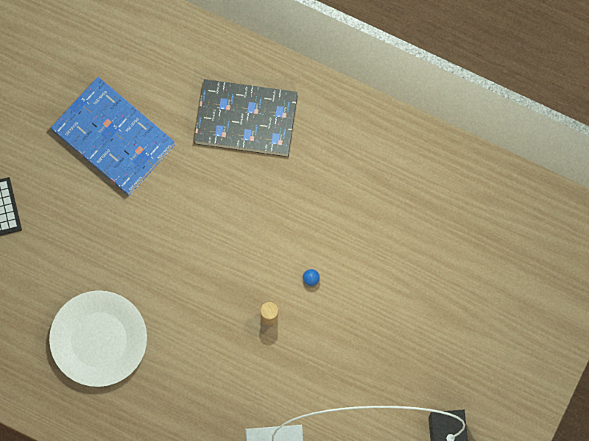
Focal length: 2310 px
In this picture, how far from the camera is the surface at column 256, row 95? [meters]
5.42
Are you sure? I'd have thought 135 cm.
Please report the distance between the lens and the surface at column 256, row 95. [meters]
5.42
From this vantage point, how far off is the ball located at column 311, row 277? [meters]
5.31
